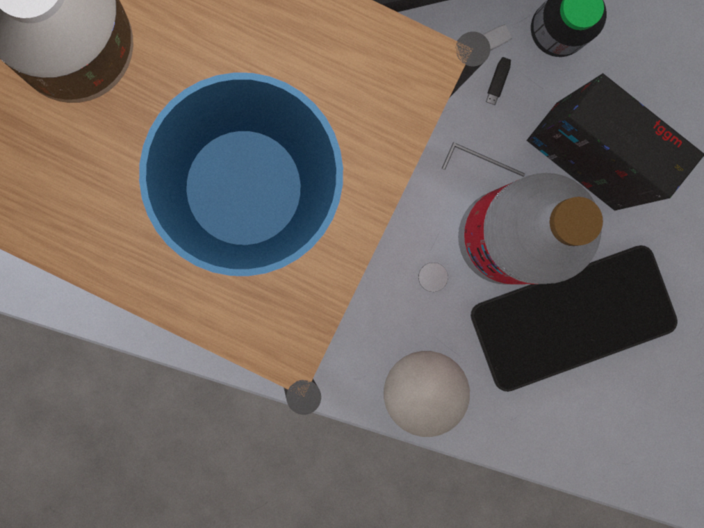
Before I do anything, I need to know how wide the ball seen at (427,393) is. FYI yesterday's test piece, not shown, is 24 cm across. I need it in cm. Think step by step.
Depth ~ 125.5 cm
Endpoints: (383, 393), (469, 393)
Apparent size = 469 - 383 = 86 px
Focal length ~ 1640 px
True size = depth * apparent size / focal length = 125.5 * 86 / 1640 = 6.6 cm
